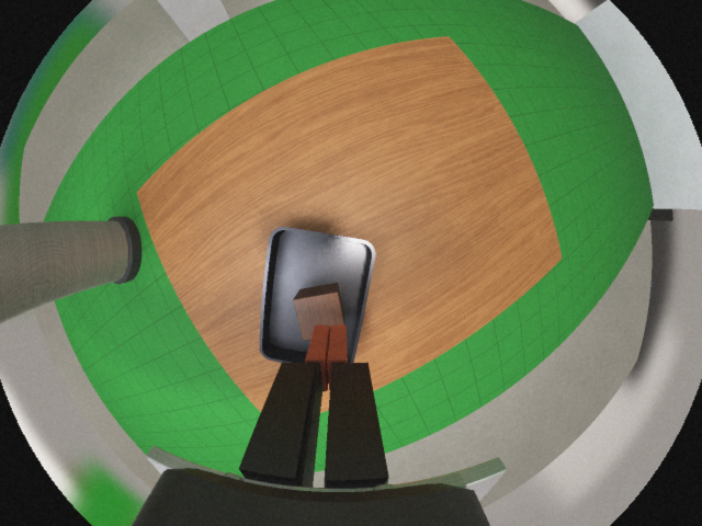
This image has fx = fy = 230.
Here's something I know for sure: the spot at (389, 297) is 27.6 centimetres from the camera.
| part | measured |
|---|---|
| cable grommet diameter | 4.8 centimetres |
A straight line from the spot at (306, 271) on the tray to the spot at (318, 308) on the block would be 5.7 centimetres long.
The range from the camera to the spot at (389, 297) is 27.6 centimetres.
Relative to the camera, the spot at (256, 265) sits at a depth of 26.2 centimetres.
